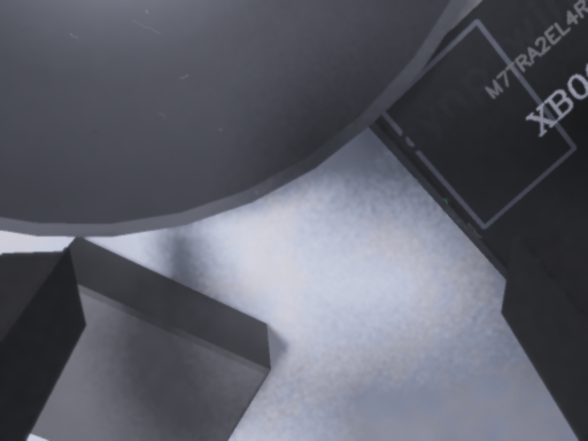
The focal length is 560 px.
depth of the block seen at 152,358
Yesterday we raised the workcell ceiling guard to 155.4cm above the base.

approx. 15.6cm

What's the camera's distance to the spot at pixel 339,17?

approx. 14cm

